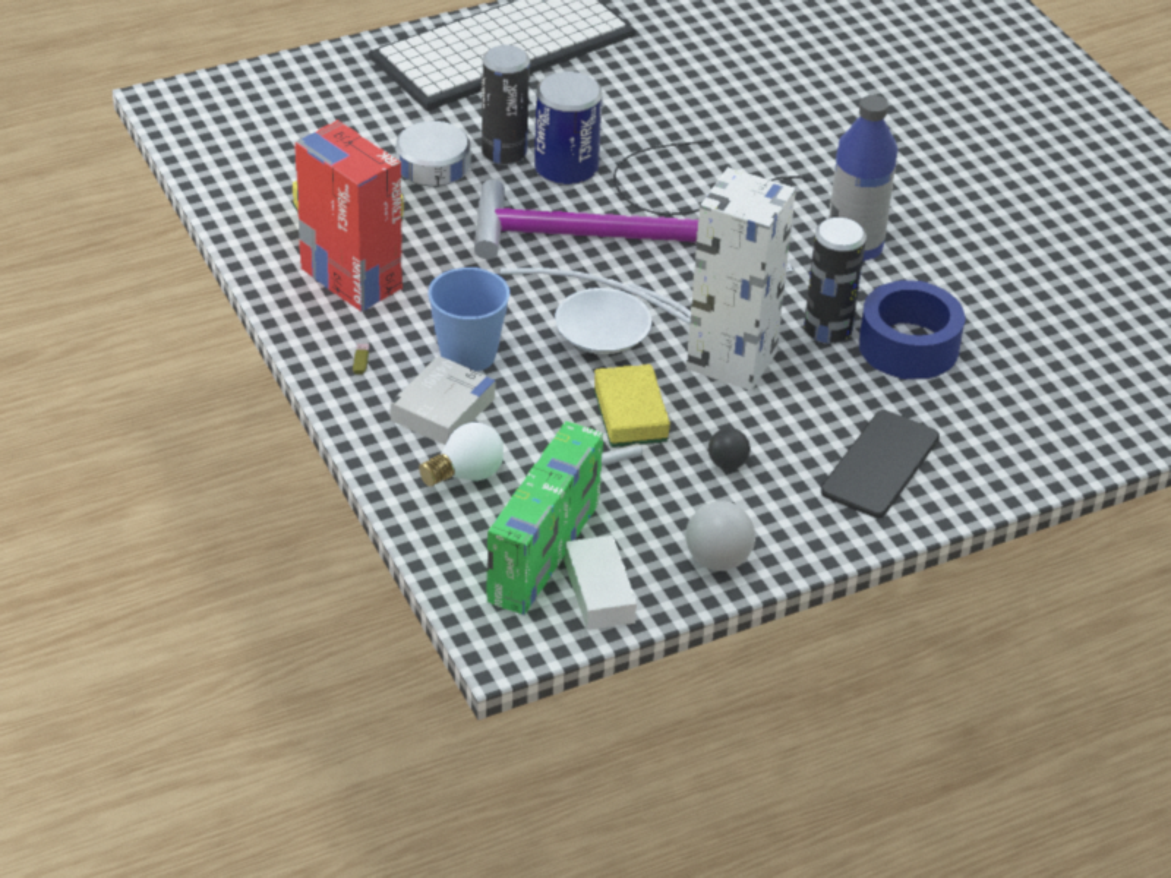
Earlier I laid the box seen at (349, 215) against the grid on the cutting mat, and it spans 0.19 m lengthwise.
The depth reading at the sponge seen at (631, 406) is 2.59 m.
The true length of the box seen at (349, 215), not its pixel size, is 0.19 m.
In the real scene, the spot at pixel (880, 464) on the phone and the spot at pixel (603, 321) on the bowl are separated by 0.35 m, point to point.
